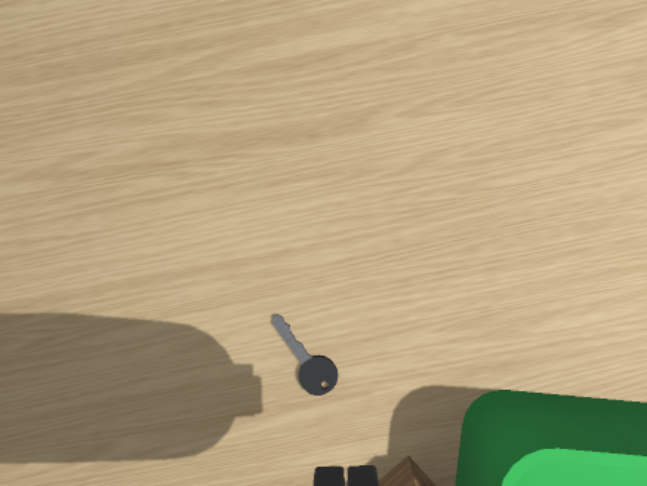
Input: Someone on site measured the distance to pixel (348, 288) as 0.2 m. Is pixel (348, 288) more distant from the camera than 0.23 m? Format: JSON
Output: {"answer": false}
